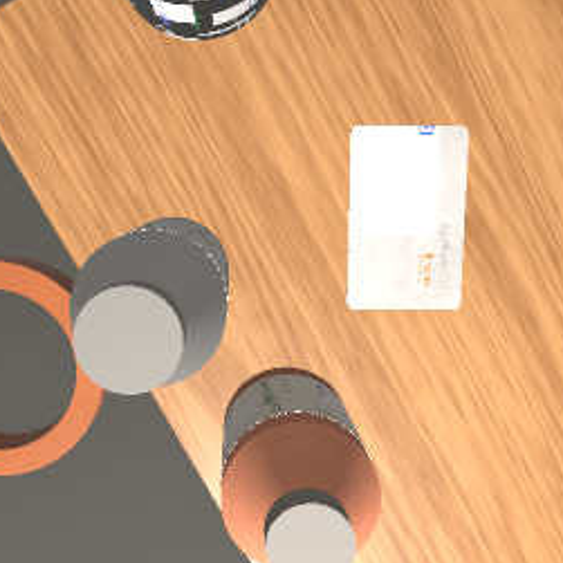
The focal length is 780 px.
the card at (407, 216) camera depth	37 cm
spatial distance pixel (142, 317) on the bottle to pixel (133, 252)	4 cm
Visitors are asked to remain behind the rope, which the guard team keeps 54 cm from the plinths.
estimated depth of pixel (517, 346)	38 cm
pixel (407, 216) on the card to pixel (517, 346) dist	8 cm
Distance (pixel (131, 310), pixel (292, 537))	10 cm
